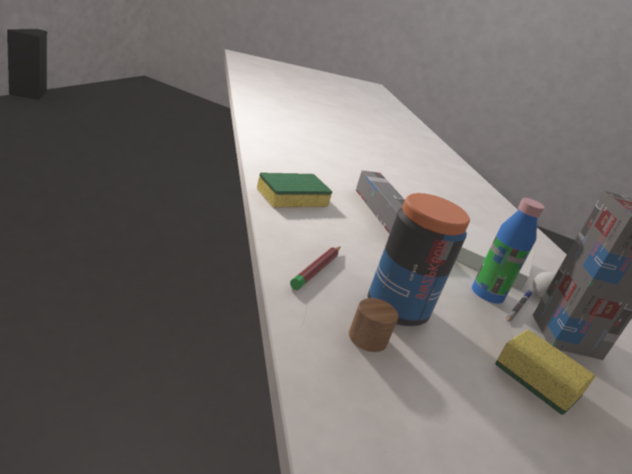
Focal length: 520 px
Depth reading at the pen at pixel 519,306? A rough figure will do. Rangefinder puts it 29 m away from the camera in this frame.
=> 29 m can't be right. It looks like about 29 inches.
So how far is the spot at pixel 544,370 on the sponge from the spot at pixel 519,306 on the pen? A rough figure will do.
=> about 7 inches
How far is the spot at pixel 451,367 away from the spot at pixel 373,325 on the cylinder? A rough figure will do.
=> about 4 inches
